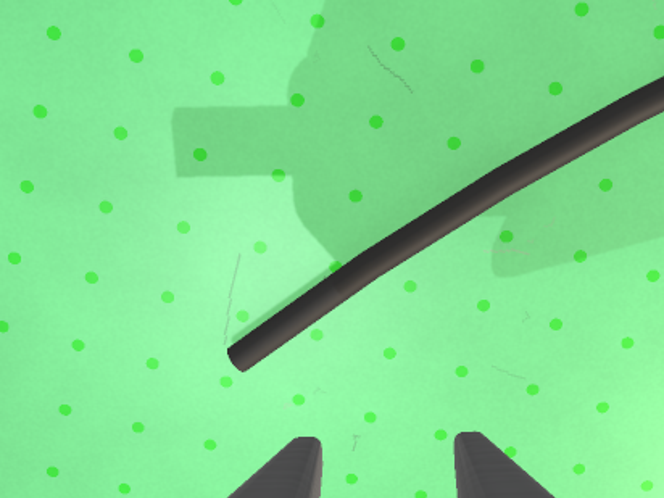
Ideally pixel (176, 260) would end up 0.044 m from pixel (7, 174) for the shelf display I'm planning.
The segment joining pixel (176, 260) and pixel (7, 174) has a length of 0.032 m.
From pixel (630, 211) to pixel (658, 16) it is 0.034 m.
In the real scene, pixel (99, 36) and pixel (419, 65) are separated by 0.053 m, point to point.
